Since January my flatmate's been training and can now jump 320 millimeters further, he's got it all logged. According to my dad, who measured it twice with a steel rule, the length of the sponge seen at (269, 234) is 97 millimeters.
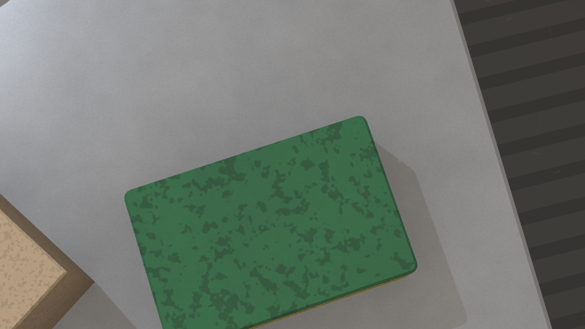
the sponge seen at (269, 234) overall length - 97 millimeters.
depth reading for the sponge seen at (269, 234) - 389 millimeters.
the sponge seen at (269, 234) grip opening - 64 millimeters.
